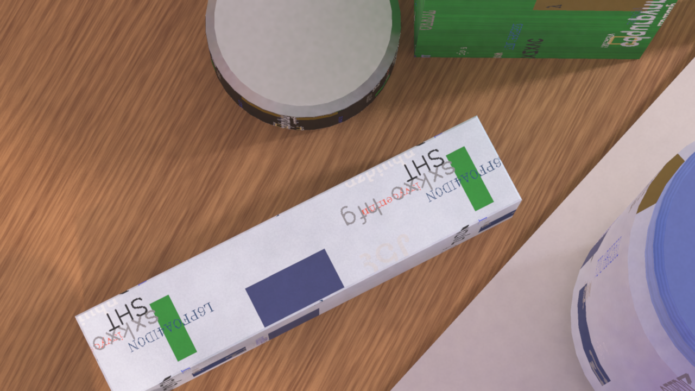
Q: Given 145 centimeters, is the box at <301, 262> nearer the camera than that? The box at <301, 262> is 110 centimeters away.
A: yes
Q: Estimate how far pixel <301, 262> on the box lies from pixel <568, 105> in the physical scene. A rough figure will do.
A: I get 20 centimeters.
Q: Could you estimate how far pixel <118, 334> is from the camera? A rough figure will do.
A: 109 centimeters.
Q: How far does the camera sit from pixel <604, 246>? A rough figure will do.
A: 68 centimeters from the camera.
